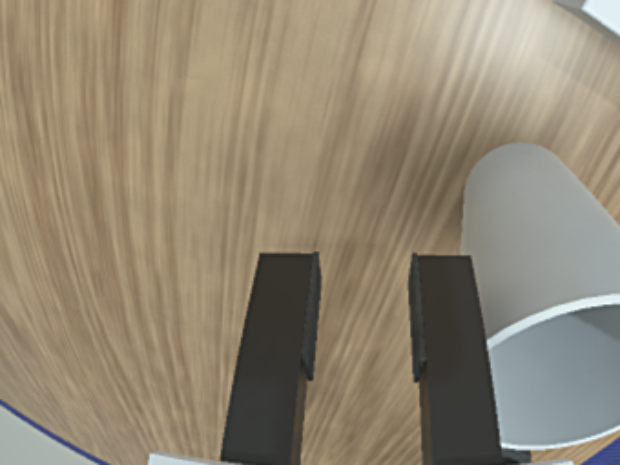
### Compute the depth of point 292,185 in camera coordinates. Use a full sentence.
Measured from the camera, point 292,185 is 0.21 m away.

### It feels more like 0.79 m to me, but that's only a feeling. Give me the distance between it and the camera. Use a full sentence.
The z-distance from the camera to point 292,185 is 0.21 m.

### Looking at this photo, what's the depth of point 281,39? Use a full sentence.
The distance between the lens and point 281,39 is 0.17 m.

